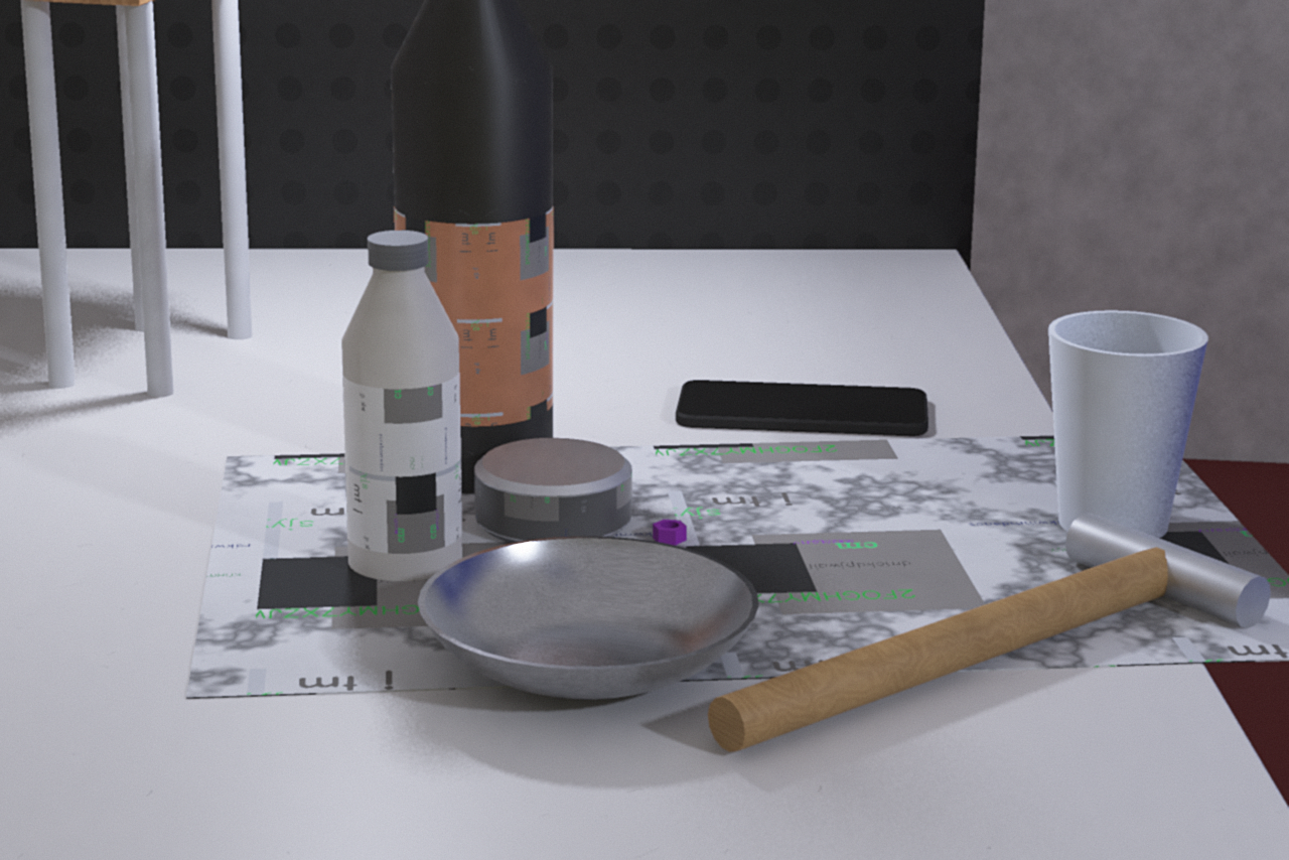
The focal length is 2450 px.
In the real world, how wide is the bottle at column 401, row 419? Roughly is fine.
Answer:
6 cm.
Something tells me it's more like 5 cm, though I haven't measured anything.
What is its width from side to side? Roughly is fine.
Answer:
6 cm.
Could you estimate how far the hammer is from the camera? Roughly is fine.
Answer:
115 cm.
